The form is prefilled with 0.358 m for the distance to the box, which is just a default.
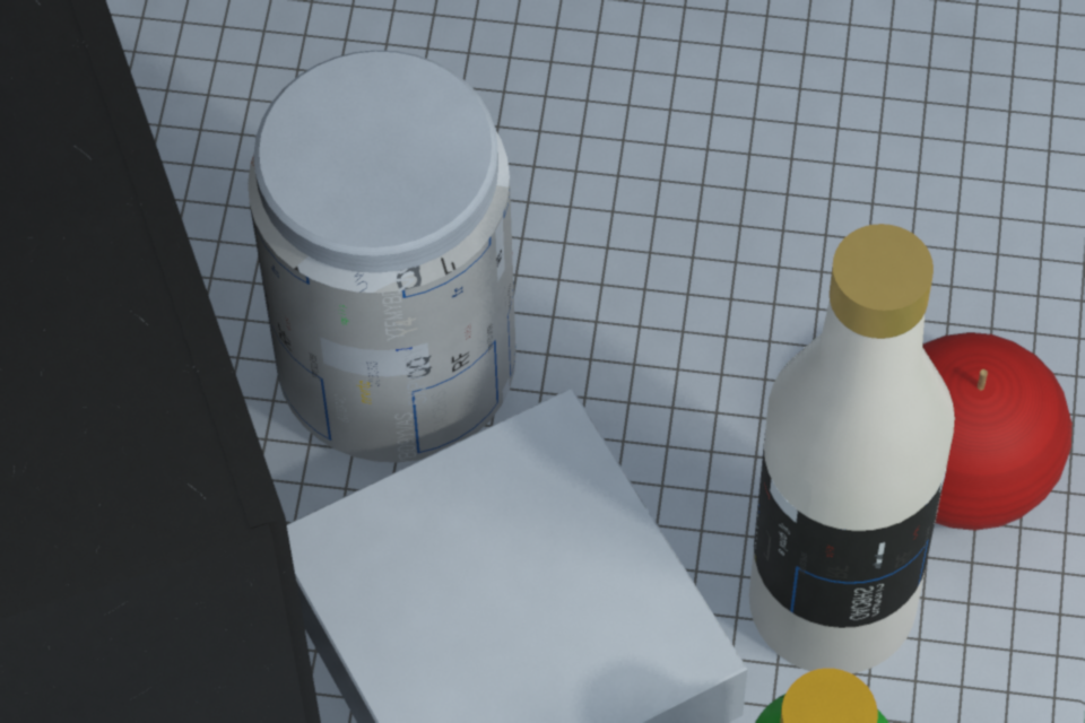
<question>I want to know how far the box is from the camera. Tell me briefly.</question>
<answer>Maybe 1.161 m.</answer>
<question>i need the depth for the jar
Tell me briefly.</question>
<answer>Depth: 1.104 m.</answer>
